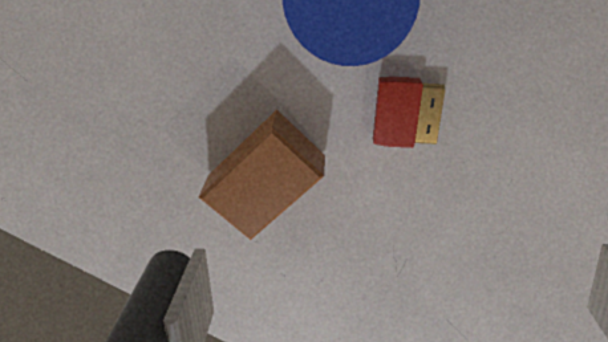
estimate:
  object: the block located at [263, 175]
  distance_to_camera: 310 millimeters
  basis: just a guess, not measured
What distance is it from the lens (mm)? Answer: 227
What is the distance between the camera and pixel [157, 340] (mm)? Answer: 69
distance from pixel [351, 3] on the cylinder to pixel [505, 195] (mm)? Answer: 137
